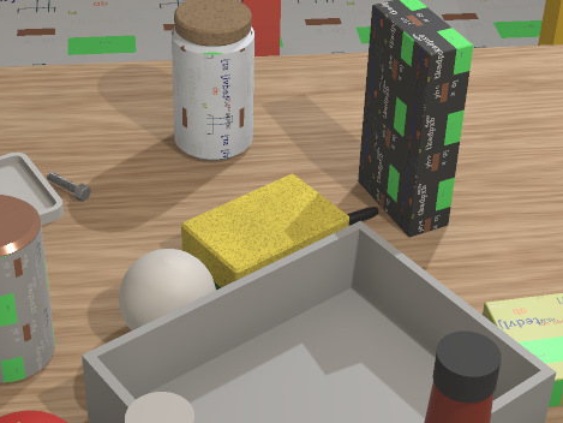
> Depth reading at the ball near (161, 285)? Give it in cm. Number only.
84.3
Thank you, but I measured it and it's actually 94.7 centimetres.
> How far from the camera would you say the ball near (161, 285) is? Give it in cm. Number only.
94.7
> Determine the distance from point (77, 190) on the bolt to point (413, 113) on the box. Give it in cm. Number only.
32.6
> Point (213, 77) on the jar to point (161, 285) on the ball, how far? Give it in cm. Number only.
26.5
